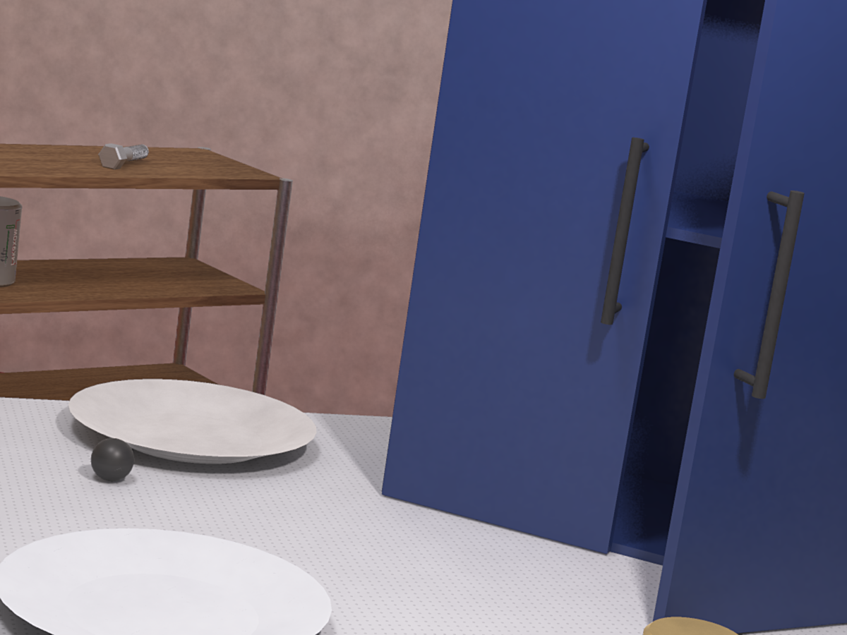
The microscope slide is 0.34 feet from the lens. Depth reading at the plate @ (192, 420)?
The plate @ (192, 420) sits about 6.5 feet away.

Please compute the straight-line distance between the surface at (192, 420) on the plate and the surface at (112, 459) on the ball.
About 0.8 feet, straight-line.

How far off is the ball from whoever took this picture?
5.8 feet from the camera.

